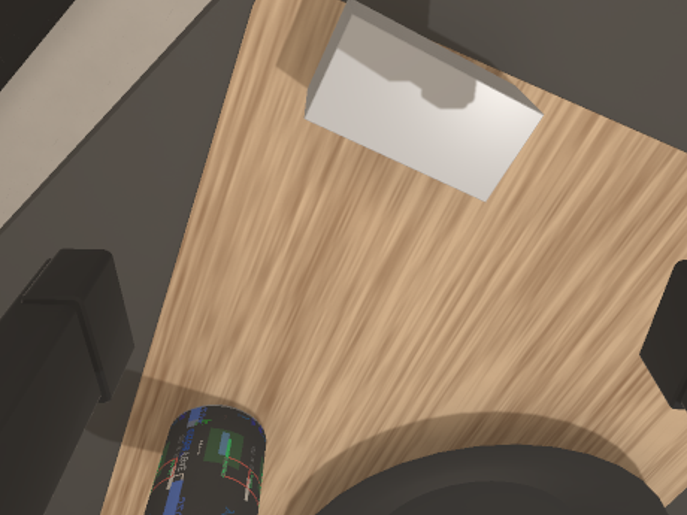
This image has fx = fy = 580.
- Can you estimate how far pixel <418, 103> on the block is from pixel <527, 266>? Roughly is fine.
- The distance from pixel <418, 103> on the block to pixel <527, 266> is 11 centimetres.
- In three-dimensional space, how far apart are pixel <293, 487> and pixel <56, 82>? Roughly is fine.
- The vector from pixel <293, 487> to pixel <56, 82> has a length of 98 centimetres.
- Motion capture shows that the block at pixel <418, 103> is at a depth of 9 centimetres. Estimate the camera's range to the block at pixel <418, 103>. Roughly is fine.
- The camera is separated from the block at pixel <418, 103> by 9 centimetres.
